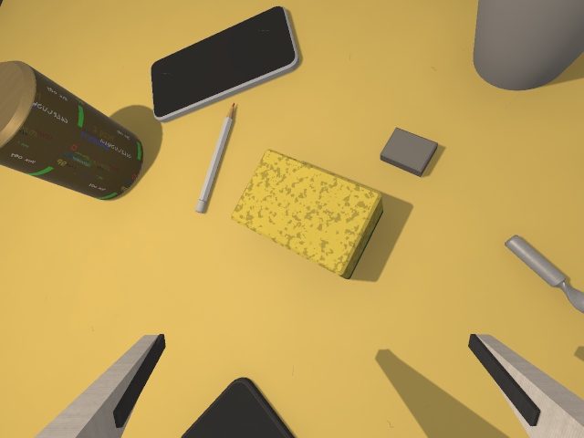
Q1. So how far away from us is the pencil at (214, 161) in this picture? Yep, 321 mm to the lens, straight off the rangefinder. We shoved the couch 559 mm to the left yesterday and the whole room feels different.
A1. Depth: 321 mm.

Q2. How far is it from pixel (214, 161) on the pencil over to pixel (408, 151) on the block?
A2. I get 181 mm.

